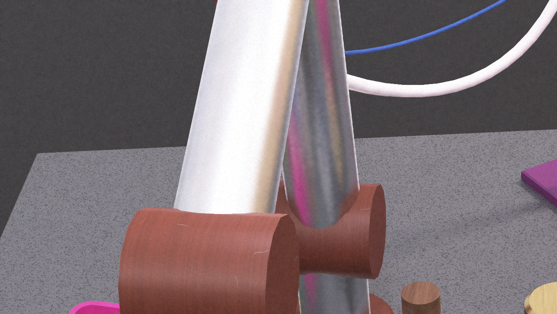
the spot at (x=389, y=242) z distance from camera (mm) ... 1560
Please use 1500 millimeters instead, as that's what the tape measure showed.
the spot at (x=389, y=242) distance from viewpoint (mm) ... 1500
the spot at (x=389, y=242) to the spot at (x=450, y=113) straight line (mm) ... 1470
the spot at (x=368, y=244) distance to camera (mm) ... 1233
